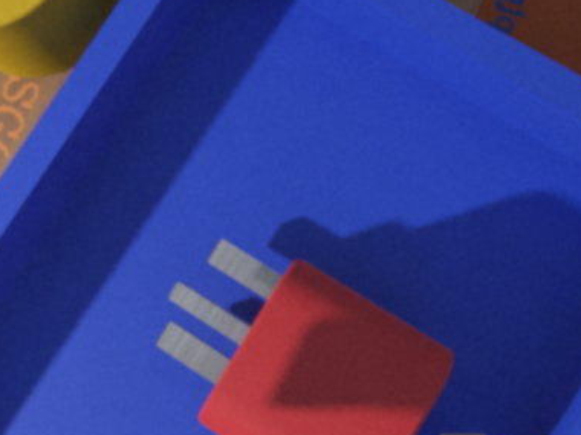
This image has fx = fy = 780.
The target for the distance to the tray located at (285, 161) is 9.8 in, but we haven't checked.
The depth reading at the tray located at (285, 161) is 7.6 in.
